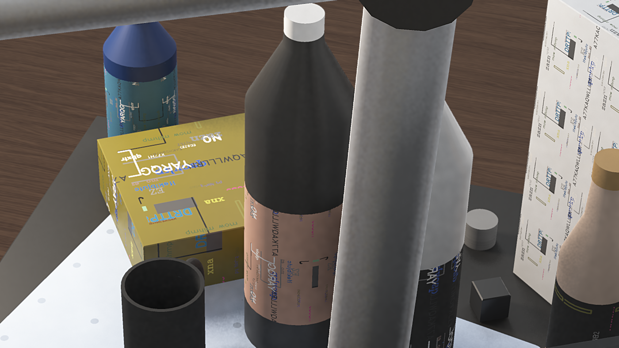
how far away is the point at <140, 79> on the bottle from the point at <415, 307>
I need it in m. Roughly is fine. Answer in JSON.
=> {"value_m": 0.4}
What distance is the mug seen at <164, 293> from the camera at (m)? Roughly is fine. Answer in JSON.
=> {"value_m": 1.4}
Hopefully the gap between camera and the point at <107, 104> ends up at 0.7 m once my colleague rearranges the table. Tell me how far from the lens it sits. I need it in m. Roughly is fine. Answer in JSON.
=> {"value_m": 1.6}
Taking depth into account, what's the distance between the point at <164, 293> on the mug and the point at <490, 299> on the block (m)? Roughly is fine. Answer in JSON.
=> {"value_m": 0.3}
